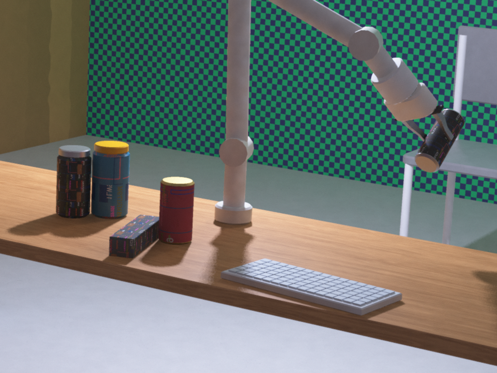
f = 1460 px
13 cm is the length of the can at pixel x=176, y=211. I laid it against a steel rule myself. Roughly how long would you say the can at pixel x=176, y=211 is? 13 cm
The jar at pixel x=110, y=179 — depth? 298 cm
